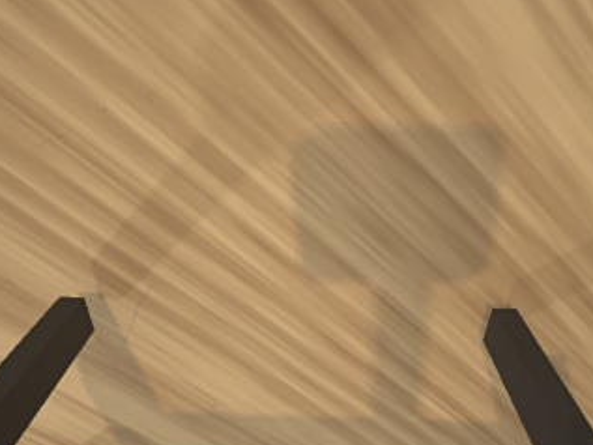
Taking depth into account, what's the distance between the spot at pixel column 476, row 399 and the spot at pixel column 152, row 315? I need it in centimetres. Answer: 10.3 cm
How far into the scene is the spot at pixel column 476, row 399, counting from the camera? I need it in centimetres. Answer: 12.8 cm
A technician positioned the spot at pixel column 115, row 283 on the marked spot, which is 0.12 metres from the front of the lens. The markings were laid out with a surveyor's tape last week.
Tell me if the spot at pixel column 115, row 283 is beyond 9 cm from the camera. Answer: yes
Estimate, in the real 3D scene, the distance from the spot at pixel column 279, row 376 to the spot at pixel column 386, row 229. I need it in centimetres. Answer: 6 cm
